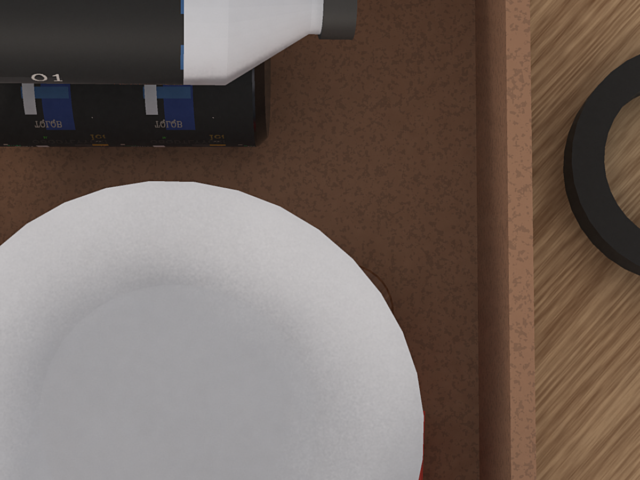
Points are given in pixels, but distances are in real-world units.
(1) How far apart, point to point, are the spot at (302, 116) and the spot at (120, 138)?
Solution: 8.9 cm
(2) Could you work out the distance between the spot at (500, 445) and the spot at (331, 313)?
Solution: 8.6 cm
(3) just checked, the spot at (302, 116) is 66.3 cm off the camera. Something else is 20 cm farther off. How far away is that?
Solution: 86.3 cm
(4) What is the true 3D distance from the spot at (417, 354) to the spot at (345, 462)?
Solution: 10.6 cm
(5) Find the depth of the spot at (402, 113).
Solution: 66.3 cm
